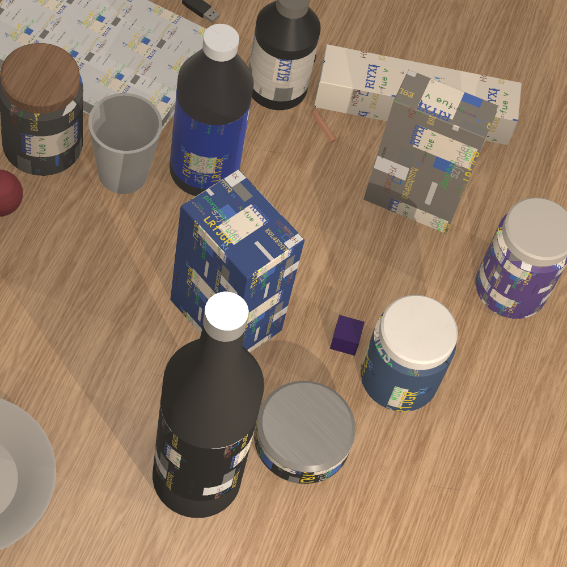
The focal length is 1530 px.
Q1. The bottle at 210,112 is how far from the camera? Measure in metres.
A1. 1.32

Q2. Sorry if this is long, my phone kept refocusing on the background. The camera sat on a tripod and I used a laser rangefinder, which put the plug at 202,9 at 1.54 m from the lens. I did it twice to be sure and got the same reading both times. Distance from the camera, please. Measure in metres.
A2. 1.54

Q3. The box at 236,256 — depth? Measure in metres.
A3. 1.23

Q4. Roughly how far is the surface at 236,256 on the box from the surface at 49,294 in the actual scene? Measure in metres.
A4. 0.23

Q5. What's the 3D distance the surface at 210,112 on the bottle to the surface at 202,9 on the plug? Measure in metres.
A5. 0.25

